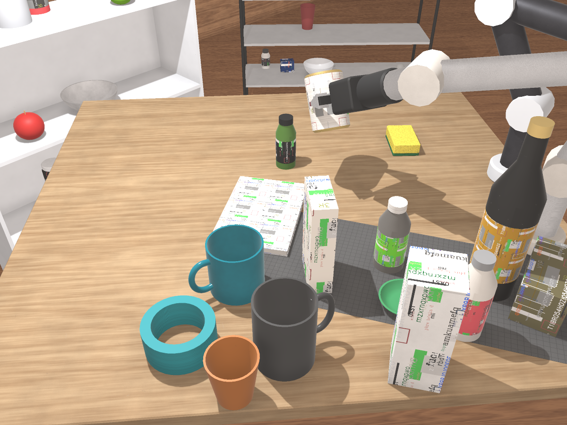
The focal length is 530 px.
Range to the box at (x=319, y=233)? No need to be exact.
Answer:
That's 79 cm.
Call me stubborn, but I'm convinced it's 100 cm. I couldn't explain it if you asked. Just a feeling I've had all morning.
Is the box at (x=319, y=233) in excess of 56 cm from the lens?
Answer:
yes
